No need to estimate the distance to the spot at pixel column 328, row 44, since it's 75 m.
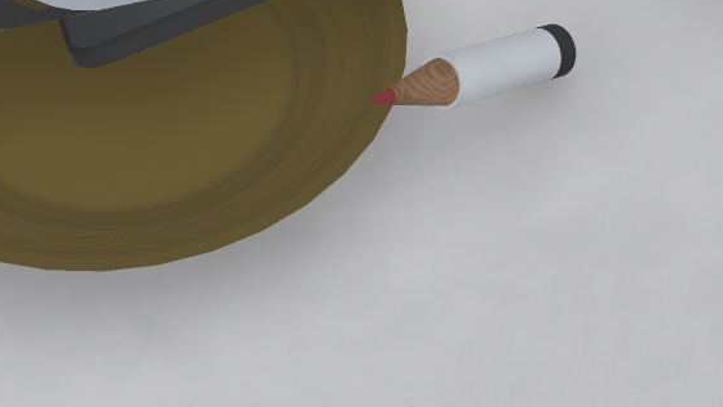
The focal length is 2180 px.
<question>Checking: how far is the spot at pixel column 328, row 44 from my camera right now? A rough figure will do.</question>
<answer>It looks closer to 75 centimetres, so I'd double-check that 75 m.</answer>
